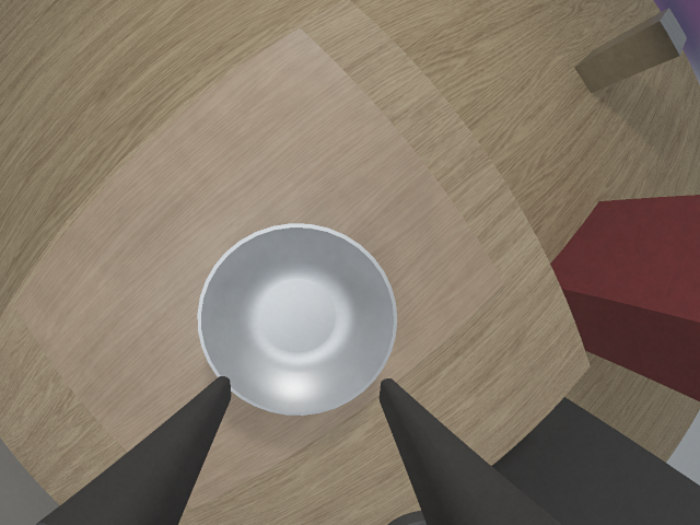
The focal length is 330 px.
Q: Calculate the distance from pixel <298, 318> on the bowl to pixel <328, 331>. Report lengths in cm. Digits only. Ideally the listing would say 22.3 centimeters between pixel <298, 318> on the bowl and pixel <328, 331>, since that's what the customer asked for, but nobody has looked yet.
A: 3
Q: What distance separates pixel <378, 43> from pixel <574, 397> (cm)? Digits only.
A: 208.8
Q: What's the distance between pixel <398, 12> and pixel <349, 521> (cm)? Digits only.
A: 171.7
